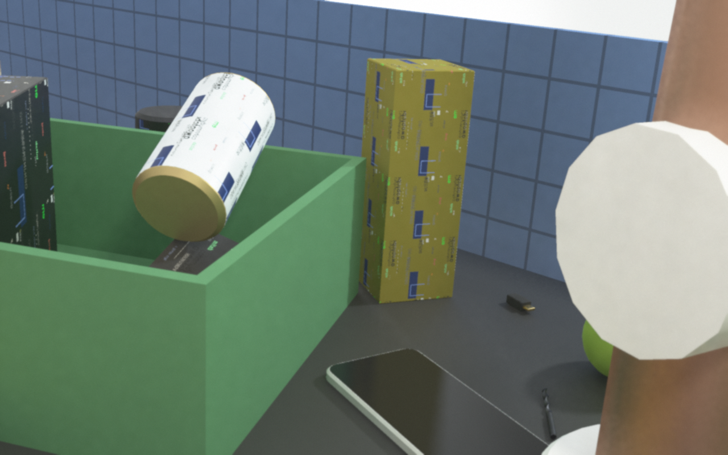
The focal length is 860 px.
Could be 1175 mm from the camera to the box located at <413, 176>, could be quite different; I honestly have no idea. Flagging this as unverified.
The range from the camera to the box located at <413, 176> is 693 mm.
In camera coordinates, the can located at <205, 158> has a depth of 564 mm.
